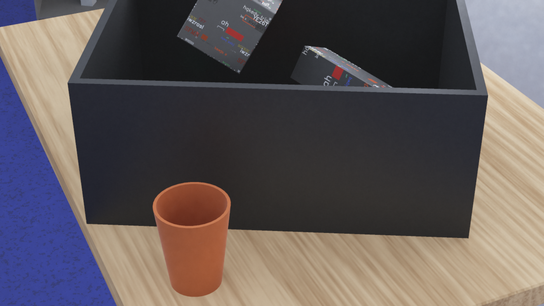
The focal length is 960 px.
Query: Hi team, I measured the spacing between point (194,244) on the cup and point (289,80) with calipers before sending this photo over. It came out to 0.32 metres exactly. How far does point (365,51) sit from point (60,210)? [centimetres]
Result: roughly 112.3 cm
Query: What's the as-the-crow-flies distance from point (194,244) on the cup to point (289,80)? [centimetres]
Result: 32 cm
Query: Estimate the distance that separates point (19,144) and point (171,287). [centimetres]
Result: roughly 148.1 cm
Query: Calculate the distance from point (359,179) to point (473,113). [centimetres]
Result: roughly 10.2 cm
